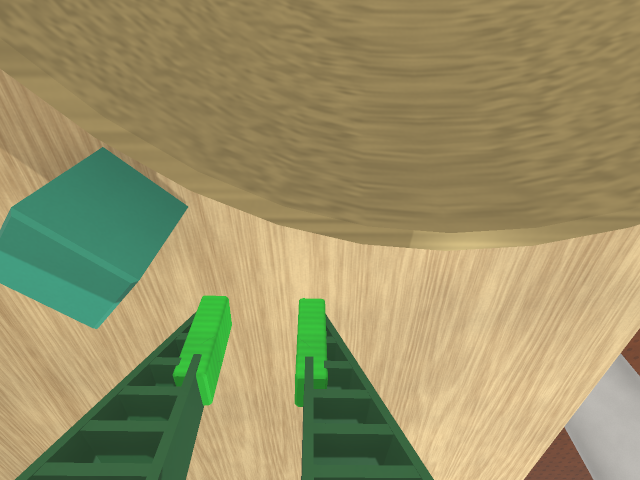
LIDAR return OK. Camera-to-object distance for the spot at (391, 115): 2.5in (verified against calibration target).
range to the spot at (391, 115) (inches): 2.5
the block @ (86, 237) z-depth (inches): 3
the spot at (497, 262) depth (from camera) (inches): 4.6
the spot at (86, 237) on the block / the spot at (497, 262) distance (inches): 4.7
